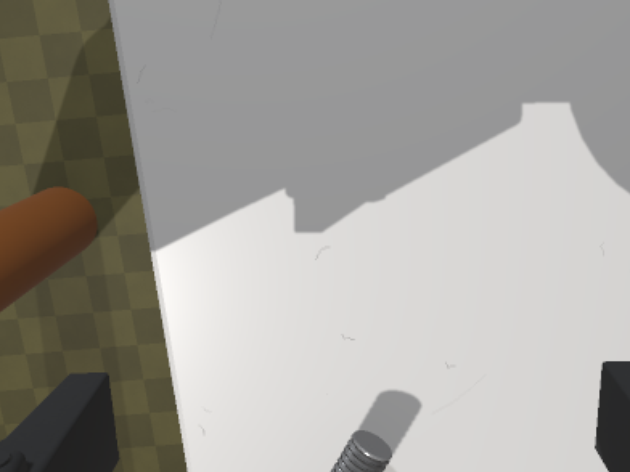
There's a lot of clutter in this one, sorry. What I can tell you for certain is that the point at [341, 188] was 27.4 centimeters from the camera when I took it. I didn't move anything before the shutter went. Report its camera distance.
27.4 centimeters.
